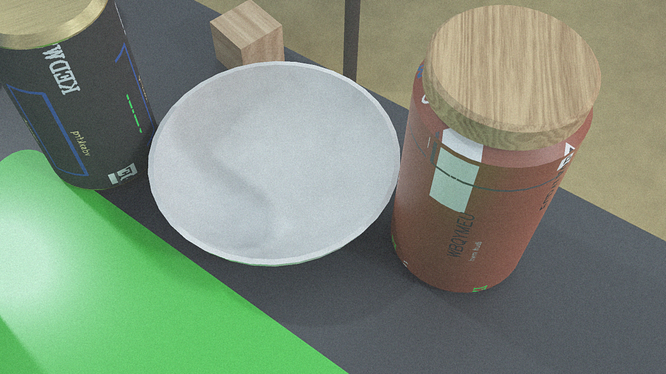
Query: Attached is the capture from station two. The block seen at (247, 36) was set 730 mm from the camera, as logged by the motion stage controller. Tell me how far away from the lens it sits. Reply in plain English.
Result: The camera is separated from the block seen at (247, 36) by 730 mm.
